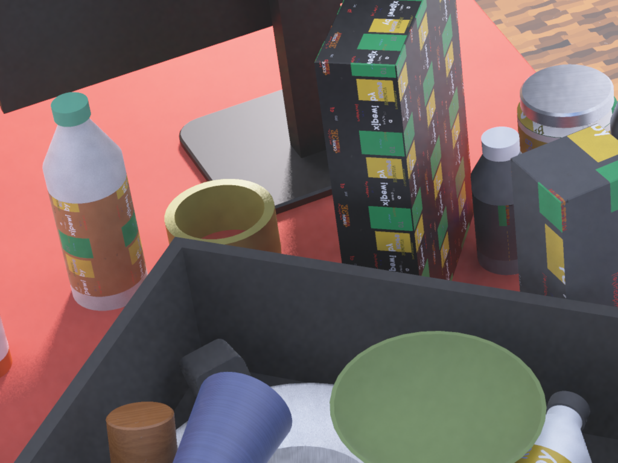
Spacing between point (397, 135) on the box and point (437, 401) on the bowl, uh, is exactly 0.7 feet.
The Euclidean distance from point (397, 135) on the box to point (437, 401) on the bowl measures 0.7 feet.
